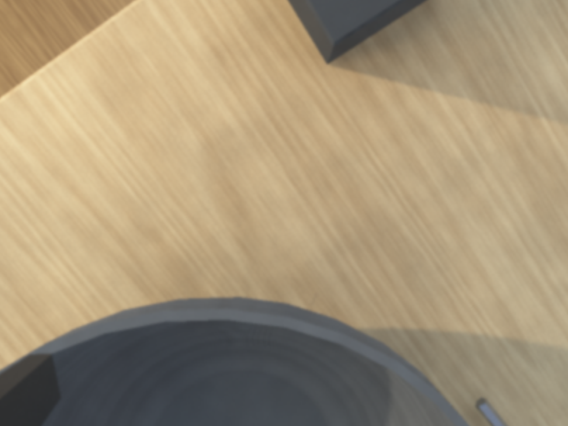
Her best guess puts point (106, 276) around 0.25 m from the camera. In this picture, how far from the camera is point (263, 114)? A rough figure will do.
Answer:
0.21 m
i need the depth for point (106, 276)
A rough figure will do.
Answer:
0.22 m
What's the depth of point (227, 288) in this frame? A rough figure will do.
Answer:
0.22 m
